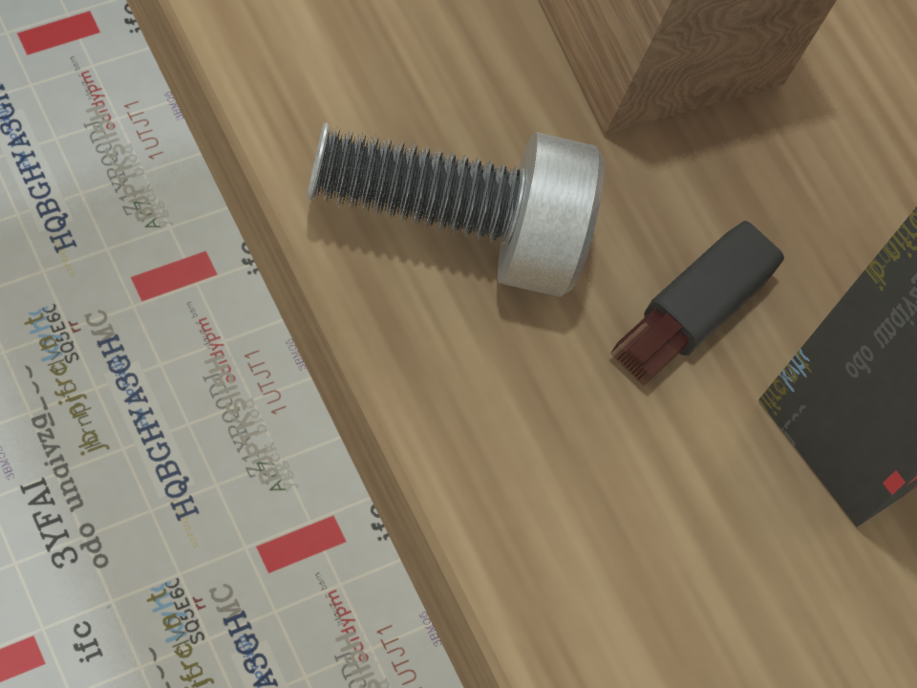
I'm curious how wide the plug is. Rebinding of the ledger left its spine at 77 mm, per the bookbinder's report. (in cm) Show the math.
Depth ~ 50.3 cm
Opposite edges: (674, 279), (719, 327)
Span in pixels = sqrt((719 - 674)**2 + (327 - 279)**2) = 66 px
Focal length ~ 2030 px
Physical span = depth * span in pixels / focal length = 50.3 * 66 / 2030 = 1.6 cm
